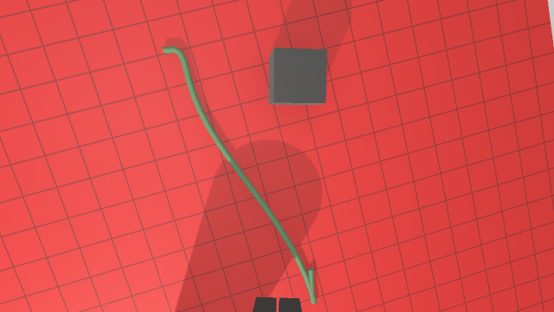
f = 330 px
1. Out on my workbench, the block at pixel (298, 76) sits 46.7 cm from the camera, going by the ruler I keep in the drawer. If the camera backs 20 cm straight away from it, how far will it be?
66.7 cm.
